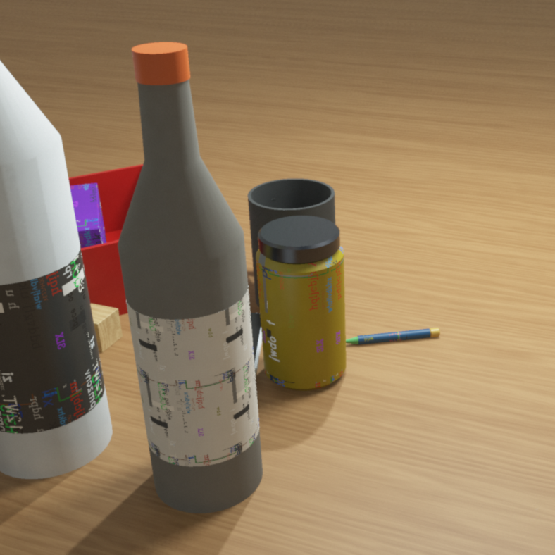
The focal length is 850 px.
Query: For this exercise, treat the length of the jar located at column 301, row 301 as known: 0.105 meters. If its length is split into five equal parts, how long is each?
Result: 0.021 meters
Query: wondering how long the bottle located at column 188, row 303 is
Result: 0.226 meters
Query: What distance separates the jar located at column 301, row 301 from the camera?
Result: 0.485 meters
